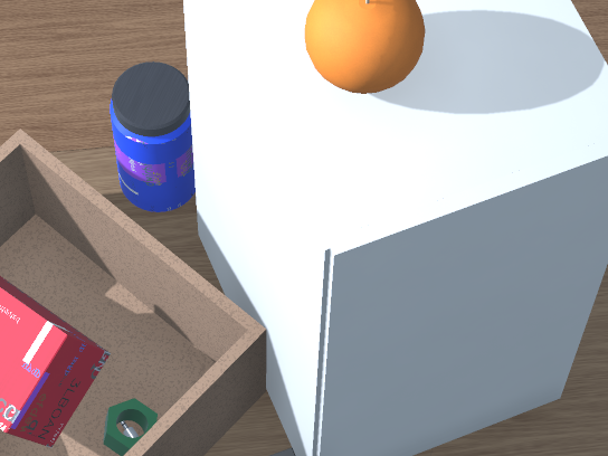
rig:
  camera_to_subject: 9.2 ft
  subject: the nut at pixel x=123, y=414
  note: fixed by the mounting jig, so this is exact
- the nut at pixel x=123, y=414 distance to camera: 9.2 ft
